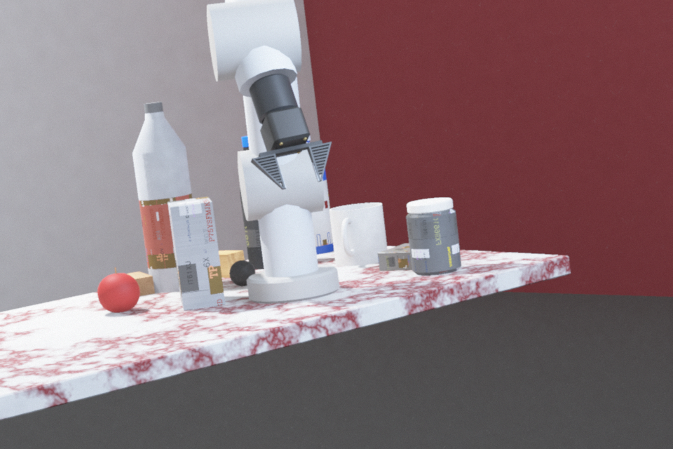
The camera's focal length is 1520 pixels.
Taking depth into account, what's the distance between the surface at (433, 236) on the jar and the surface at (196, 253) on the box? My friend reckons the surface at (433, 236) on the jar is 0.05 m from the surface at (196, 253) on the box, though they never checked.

0.36 m

